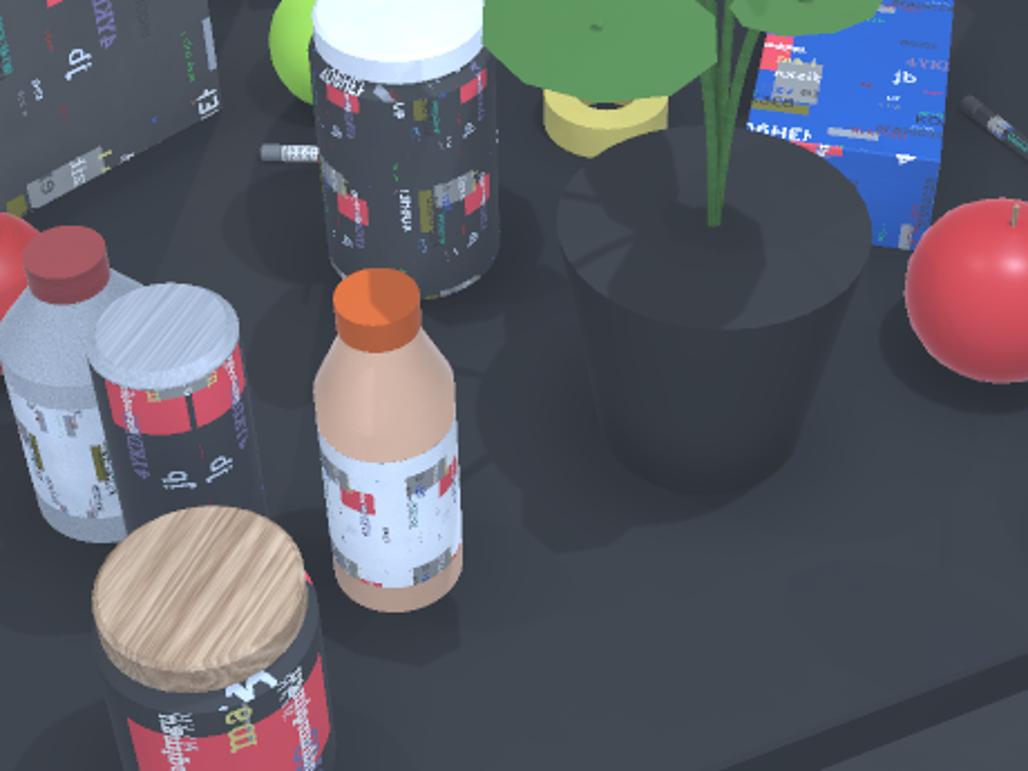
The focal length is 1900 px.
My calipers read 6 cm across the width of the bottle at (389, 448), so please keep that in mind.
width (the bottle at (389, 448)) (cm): 6
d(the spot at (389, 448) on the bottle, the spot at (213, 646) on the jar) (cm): 13
